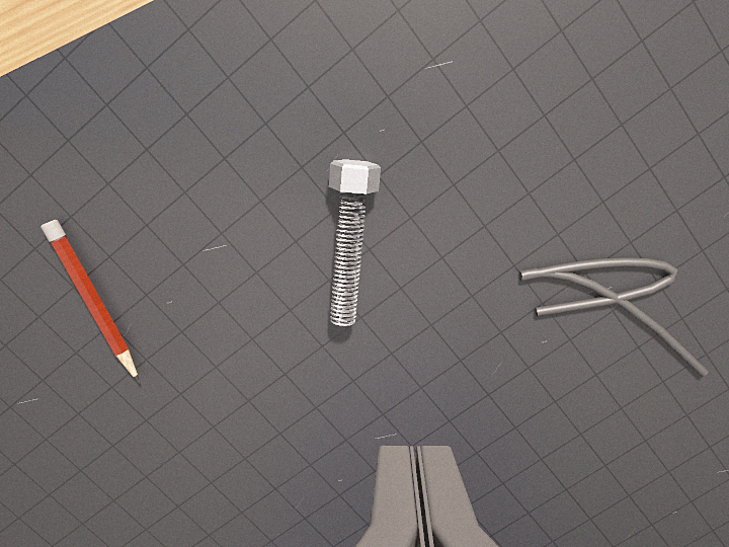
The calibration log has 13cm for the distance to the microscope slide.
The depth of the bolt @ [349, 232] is 34cm.
